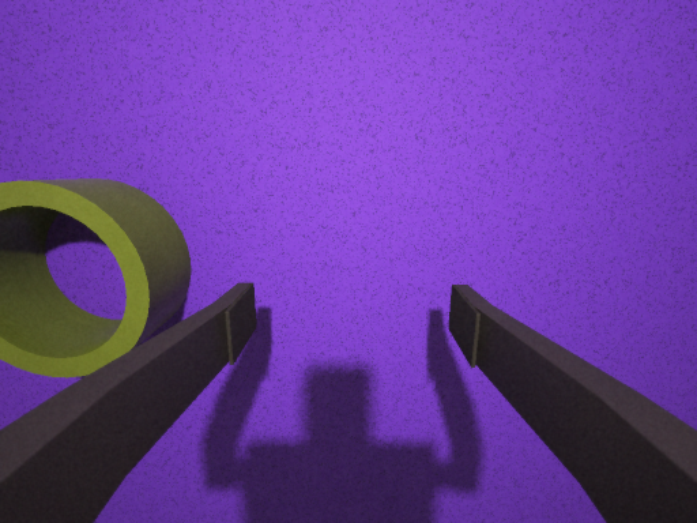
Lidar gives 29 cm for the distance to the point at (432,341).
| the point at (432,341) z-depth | 29 cm |
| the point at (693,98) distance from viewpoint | 24.6 cm |
